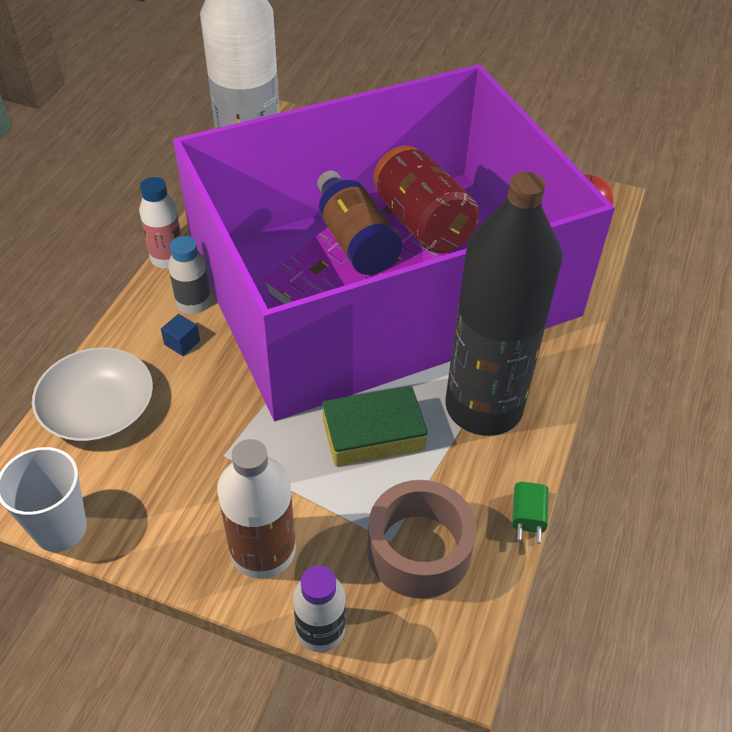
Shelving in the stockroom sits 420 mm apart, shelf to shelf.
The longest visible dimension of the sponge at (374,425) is 104 mm.
